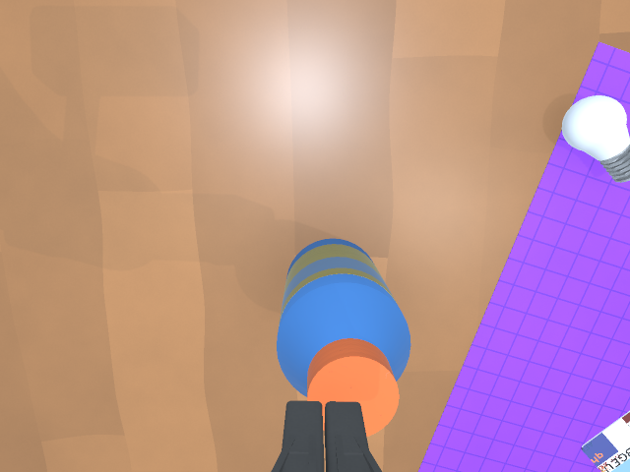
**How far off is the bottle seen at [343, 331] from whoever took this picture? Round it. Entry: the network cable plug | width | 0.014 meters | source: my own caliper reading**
The camera sees the bottle seen at [343, 331] at a depth of 0.15 meters.

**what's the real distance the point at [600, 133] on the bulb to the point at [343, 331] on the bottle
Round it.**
The vector from the point at [600, 133] on the bulb to the point at [343, 331] on the bottle has a length of 0.17 meters.

